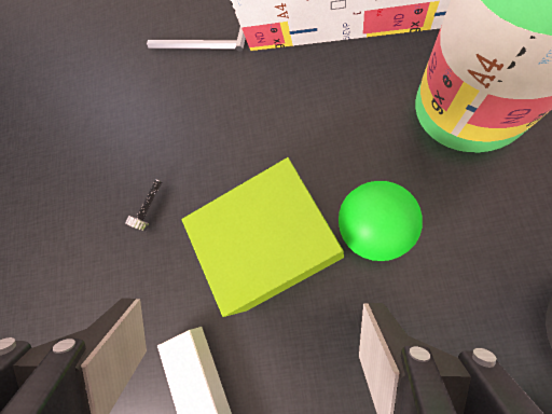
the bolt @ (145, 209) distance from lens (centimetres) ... 22
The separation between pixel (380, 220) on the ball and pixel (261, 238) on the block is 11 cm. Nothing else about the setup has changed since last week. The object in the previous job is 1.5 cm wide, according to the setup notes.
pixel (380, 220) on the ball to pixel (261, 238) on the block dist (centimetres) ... 11
